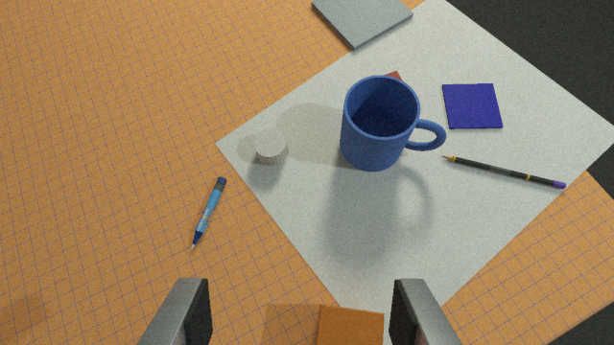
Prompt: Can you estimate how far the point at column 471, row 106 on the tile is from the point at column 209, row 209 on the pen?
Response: 34.5 cm

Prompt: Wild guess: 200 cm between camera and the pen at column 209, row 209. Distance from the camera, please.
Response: 38.3 cm

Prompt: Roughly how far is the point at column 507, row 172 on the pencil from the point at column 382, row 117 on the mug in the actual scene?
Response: 15.6 cm

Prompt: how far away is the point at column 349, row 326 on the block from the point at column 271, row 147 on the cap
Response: 20.7 cm

